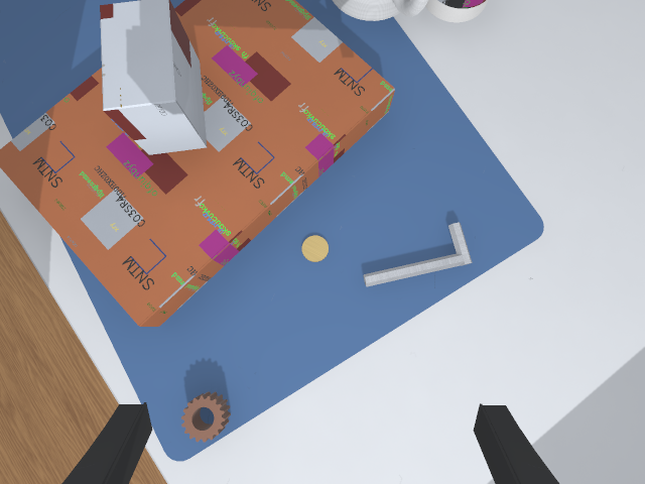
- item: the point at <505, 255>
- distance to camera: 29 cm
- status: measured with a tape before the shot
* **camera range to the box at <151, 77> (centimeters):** 21.9
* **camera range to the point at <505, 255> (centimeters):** 29
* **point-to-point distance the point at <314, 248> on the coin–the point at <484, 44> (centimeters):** 21.4
